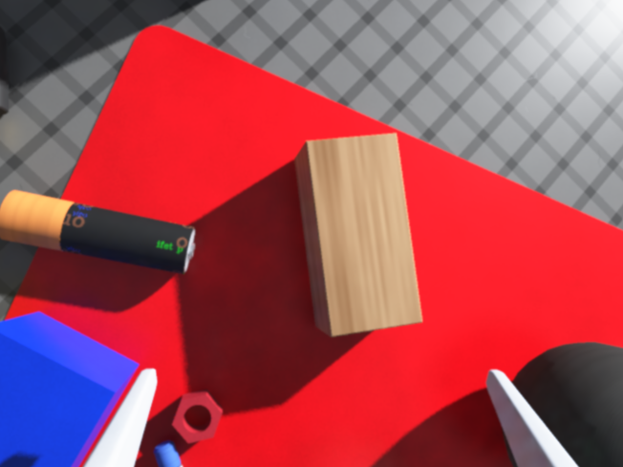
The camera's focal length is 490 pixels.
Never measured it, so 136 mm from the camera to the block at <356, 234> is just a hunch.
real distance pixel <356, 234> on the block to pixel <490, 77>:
108 mm
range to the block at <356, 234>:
177 mm
